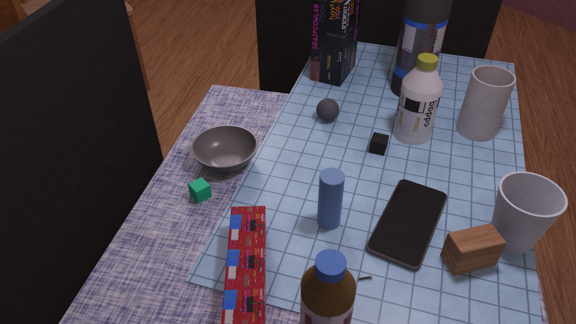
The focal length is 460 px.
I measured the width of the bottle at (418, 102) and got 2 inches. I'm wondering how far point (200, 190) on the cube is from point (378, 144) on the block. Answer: 9.7 inches
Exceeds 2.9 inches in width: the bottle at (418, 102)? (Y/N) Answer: N
